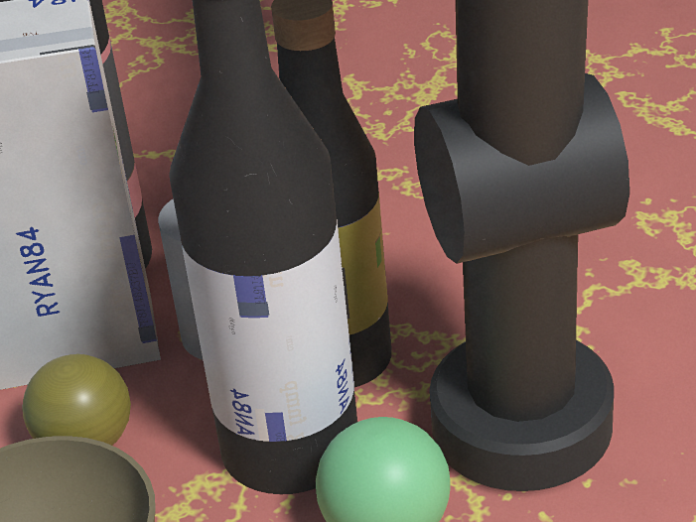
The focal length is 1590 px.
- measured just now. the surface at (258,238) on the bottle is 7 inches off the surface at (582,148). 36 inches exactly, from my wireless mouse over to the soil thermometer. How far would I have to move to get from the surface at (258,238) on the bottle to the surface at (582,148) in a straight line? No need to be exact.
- 7 inches, as you mentioned.
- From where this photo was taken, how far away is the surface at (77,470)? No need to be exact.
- It's 38 inches away.
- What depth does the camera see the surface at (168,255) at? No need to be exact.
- The depth is 41 inches.
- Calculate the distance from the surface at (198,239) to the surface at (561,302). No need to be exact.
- It comes to 8 inches.
